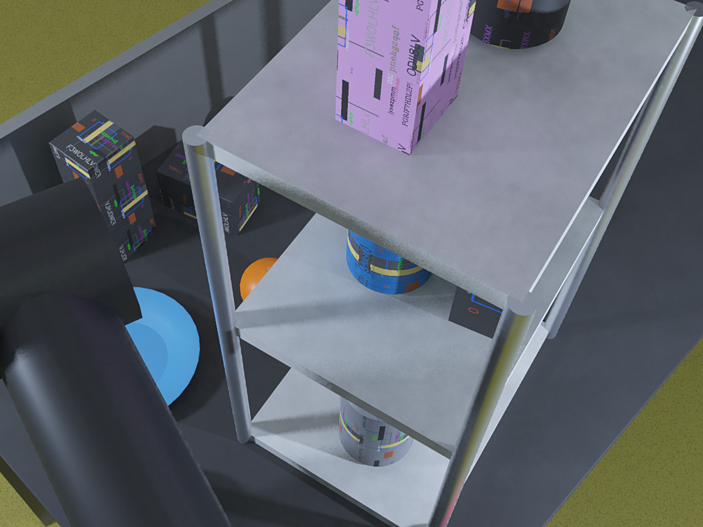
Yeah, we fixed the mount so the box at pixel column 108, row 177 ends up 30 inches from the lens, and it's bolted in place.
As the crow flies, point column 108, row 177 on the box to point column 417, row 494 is 15 inches.
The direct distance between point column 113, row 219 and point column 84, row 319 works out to 17 inches.
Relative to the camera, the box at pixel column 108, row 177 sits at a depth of 30 inches.
